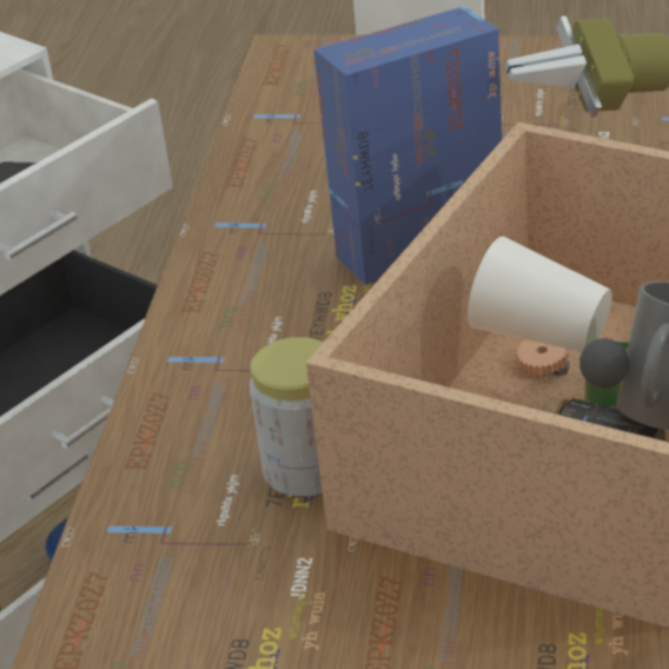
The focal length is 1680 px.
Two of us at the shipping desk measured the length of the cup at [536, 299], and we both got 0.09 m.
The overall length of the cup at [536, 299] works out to 0.09 m.
